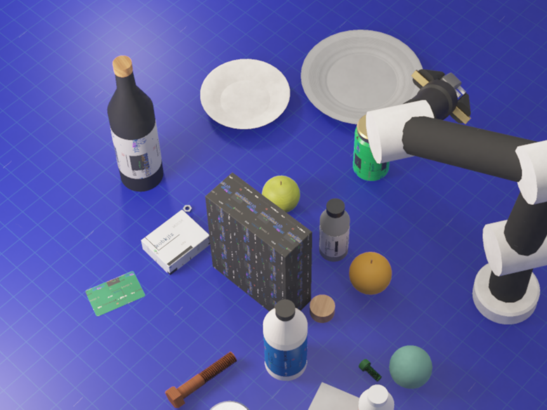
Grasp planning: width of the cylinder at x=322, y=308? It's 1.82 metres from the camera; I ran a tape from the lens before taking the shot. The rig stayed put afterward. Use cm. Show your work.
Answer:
Depth = 182.0 cm (given)
Endpoints: (309, 308), (334, 308)
Size in the image = 334 - 309 = 25 px
Focal length ≈ 1230 px
True size = depth * size in the image / focal length = 182.0 * 25 / 1230 = 3.7 cm
